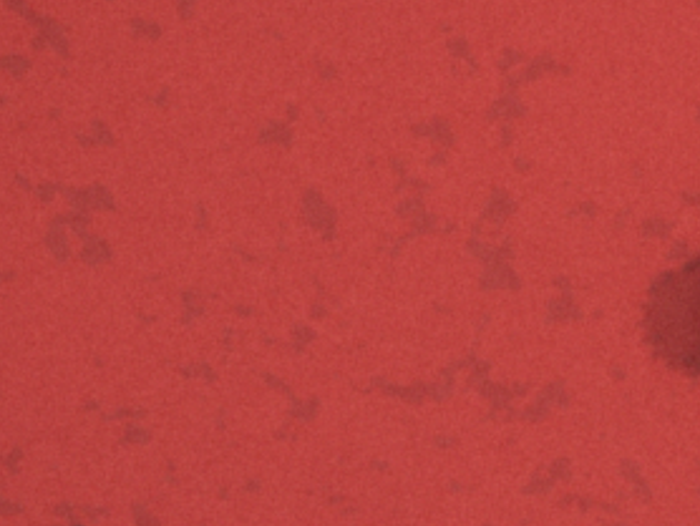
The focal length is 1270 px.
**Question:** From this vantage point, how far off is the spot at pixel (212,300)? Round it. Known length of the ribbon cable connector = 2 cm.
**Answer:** about 27 cm

